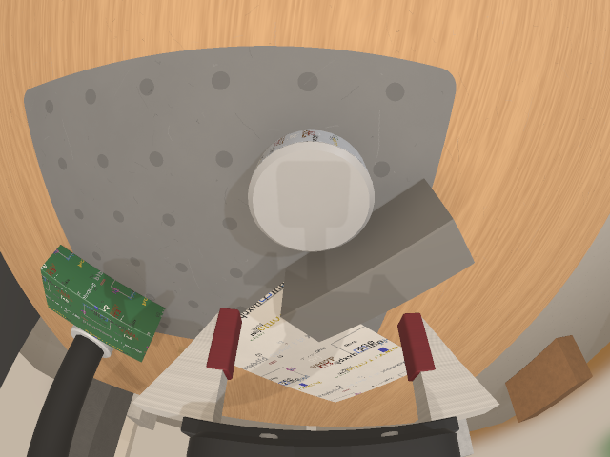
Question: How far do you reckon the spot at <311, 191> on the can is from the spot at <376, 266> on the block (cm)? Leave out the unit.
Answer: 6.4

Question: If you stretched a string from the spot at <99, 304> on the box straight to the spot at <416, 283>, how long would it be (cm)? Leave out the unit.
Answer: 32.6

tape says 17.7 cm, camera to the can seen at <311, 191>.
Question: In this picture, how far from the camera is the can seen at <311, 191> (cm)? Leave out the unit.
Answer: 17.7

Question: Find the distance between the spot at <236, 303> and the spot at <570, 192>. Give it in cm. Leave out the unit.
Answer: 38.9

